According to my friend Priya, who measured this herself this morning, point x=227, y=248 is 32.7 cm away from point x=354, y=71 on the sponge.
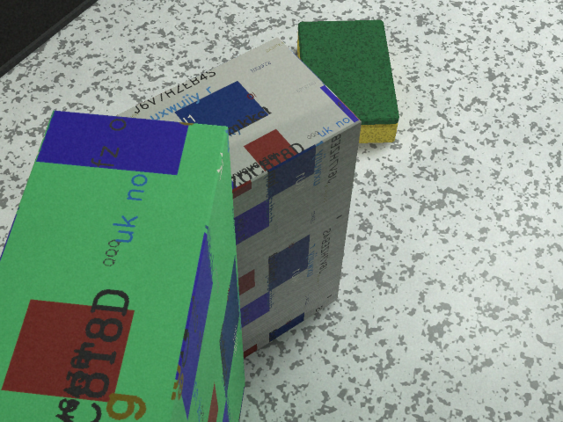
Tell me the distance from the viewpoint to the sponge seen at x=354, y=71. It's 65.3 cm away.
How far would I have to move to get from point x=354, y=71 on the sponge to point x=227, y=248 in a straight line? Based on your figure, 32.7 cm.
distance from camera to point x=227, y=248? 36.3 cm.
